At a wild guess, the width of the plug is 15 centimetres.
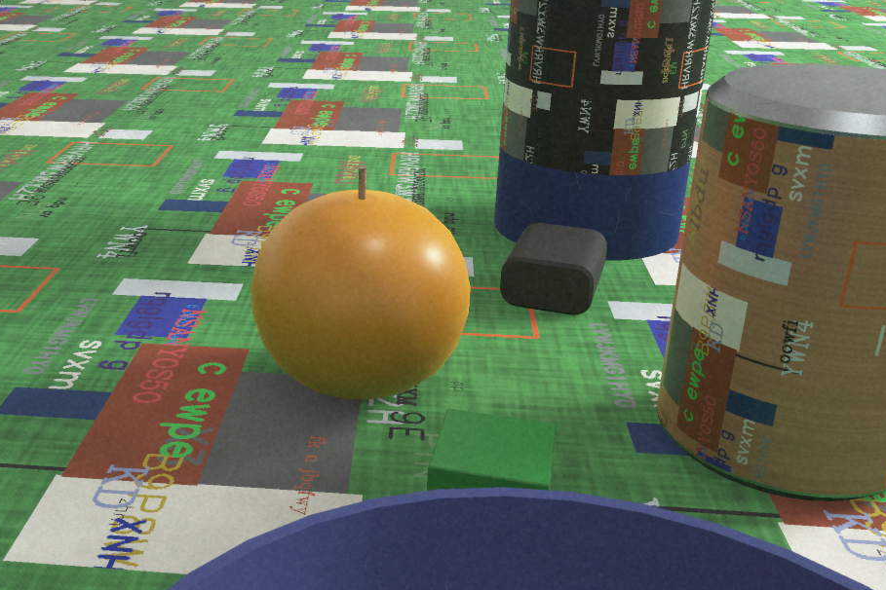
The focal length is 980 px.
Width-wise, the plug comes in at 4 centimetres.
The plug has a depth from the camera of 38 centimetres.
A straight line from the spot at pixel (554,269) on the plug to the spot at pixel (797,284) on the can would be 13 centimetres long.
